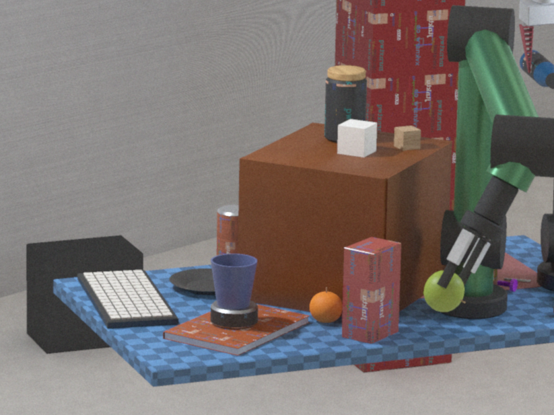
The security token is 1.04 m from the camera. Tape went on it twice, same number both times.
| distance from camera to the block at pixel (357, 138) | 5.27 m |
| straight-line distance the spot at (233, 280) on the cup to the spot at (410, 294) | 0.39 m |
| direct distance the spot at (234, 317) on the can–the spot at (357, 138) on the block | 0.43 m |
